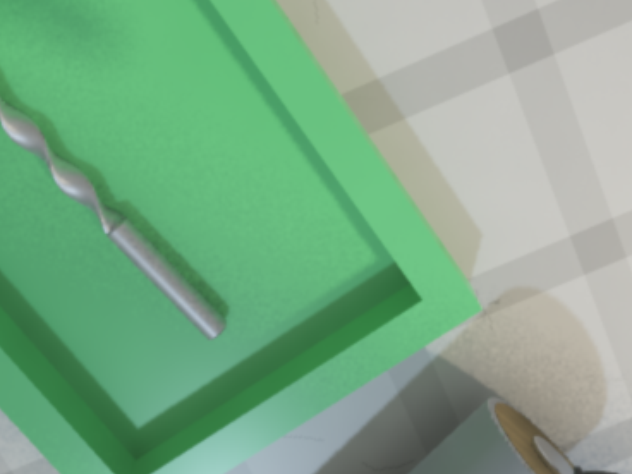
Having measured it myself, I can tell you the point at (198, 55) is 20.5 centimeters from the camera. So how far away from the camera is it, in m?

0.205 m

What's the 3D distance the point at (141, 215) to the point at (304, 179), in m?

approximately 0.038 m

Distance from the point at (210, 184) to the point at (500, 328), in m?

approximately 0.08 m

